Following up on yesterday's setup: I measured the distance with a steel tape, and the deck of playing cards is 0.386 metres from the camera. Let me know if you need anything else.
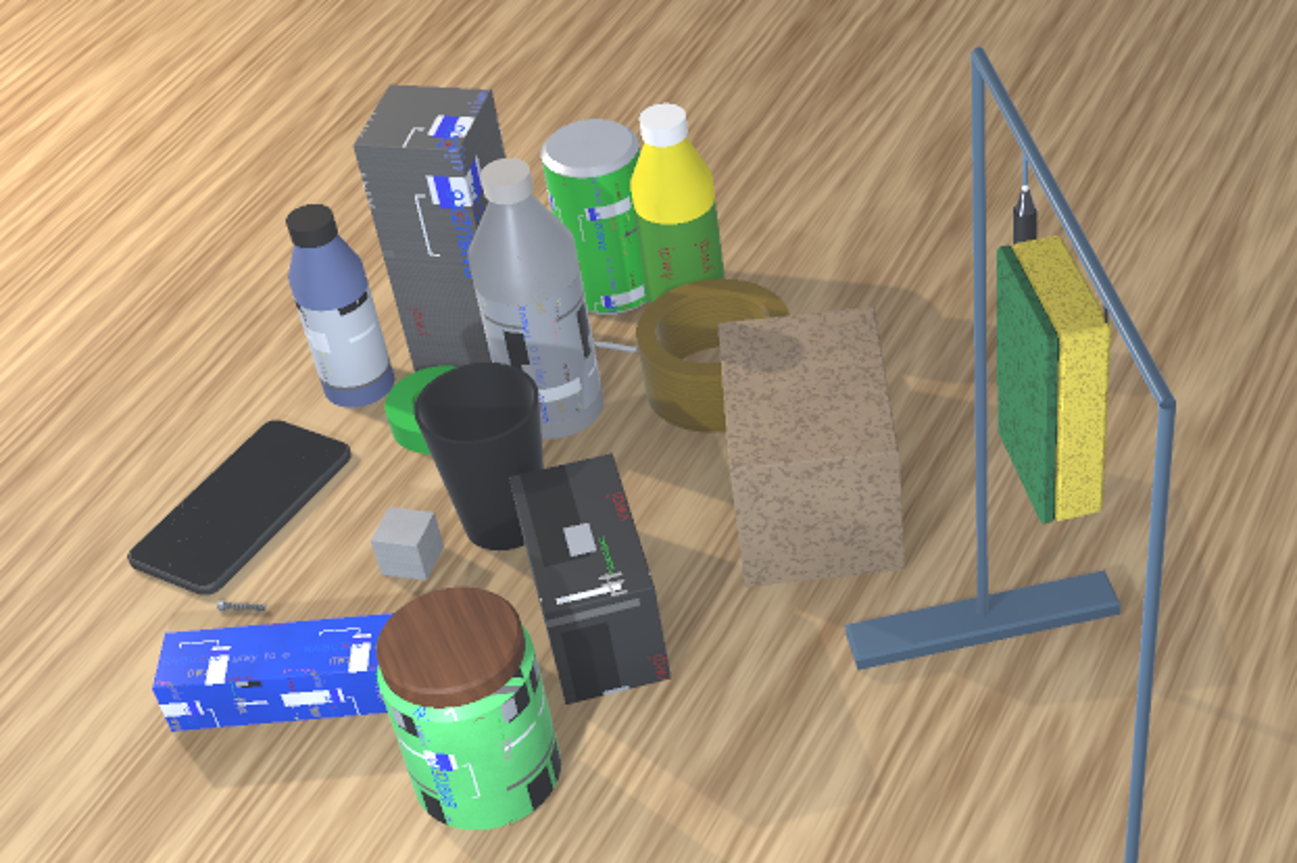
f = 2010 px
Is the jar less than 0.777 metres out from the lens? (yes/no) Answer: no
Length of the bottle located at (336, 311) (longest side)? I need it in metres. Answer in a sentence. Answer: I make the bottle located at (336, 311) about 0.143 metres.
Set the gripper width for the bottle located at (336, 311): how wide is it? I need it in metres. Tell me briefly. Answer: Around 0.046 metres across.
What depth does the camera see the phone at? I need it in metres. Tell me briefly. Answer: Around 1.291 metres.
